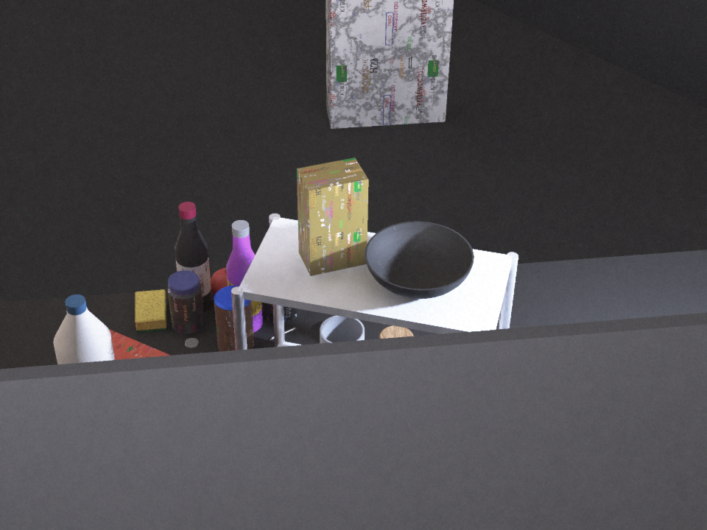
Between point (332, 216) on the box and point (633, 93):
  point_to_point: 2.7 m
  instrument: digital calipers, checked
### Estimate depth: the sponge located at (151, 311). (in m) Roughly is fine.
2.2 m

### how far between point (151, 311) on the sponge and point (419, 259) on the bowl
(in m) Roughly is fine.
0.6 m

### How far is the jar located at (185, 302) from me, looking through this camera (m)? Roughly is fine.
2.2 m

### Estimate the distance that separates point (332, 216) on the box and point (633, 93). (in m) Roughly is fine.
2.7 m

